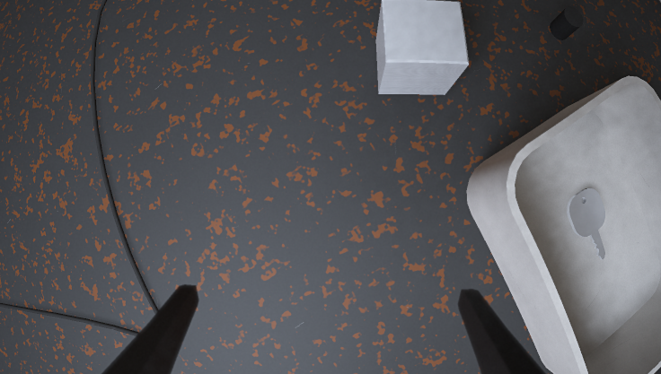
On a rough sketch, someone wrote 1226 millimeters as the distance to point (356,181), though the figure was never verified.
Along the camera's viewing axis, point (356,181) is 213 millimeters out.
